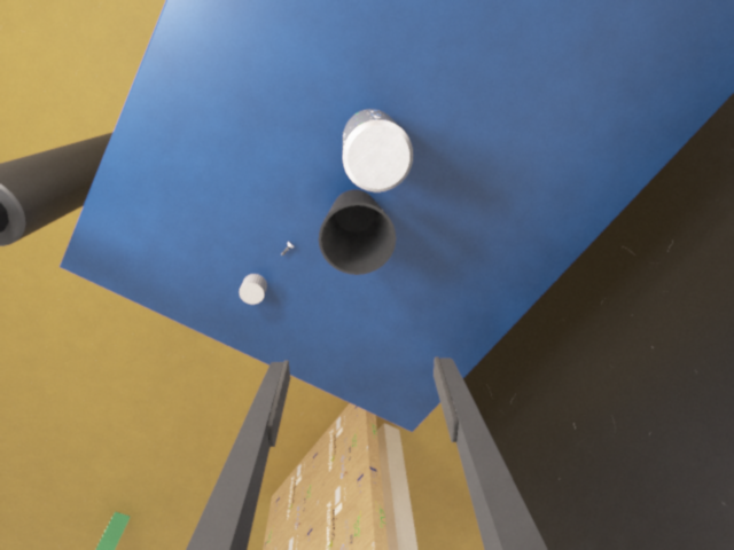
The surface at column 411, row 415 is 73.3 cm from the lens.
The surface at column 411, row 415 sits 73.3 cm from the camera.
